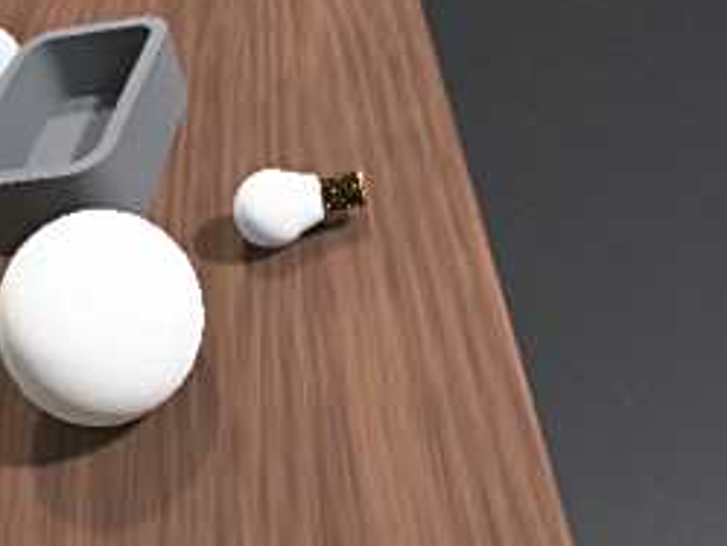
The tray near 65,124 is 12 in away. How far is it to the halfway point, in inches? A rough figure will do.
6 in.

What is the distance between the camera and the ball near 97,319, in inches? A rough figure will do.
7 in.

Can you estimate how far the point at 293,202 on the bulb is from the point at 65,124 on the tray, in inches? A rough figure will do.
5 in.

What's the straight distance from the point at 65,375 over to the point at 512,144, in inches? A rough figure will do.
58 in.

